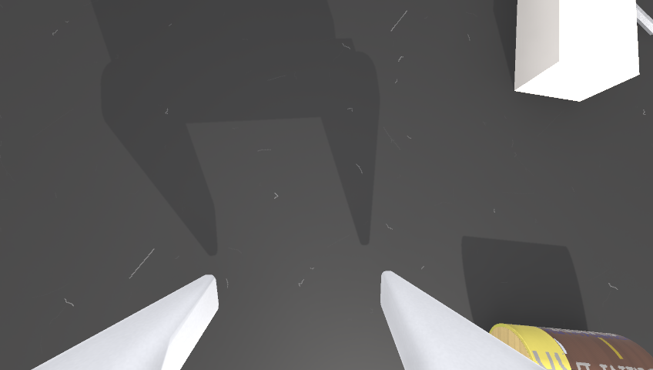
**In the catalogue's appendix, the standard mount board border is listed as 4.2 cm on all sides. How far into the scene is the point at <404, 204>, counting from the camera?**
Around 12 cm

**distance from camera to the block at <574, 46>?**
Around 10.9 cm

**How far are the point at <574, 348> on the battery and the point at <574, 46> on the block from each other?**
Around 12.6 cm

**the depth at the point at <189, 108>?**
Around 12.3 cm

